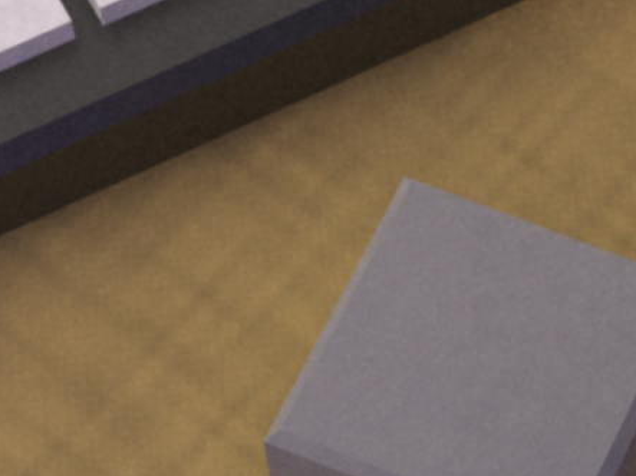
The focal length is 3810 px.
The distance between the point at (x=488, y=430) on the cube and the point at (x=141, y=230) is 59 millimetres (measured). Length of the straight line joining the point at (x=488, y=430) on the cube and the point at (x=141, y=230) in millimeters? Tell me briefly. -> You said it's 59 millimetres.
